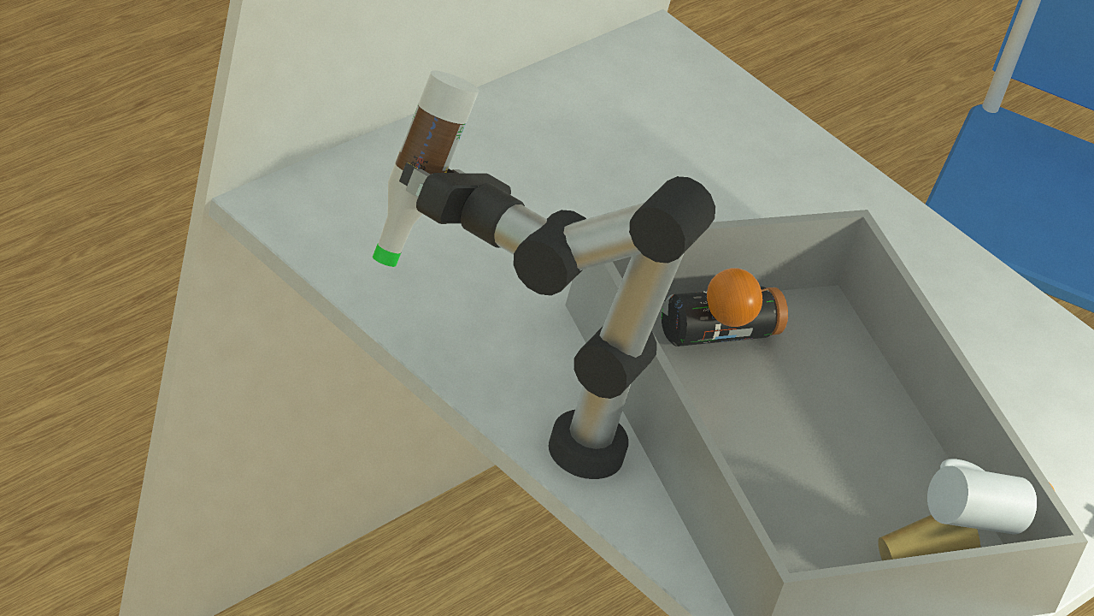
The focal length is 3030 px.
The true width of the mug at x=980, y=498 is 0.07 meters.
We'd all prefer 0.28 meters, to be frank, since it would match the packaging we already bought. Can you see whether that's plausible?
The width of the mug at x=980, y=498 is 0.07 meters.
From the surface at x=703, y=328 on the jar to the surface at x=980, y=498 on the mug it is 0.47 meters.
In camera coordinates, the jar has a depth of 3.77 meters.
